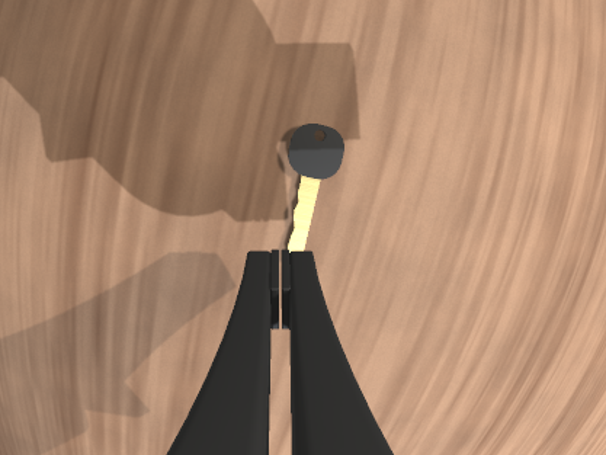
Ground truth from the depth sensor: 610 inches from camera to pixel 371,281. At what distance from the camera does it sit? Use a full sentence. I think there's been a mix-up: it looks like 5.5 inches, not 610 inches.
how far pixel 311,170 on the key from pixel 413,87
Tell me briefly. About 1.9 inches, straight-line.
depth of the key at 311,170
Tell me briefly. About 4.8 inches from the camera.
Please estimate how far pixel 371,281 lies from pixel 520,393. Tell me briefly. Looks like 4.9 inches.
